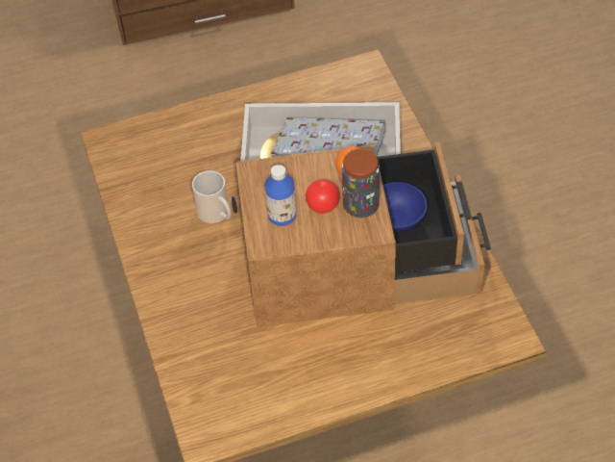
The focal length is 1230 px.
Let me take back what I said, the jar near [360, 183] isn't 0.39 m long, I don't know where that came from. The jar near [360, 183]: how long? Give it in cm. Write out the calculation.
Depth ≈ 254.2 cm
Edges: (360, 149), (360, 217)
Size in the image = 217 - 149 = 68 px
Actual size = depth * size in the image / focal length = 254.2 * 68 / 1230 = 14.1 cm
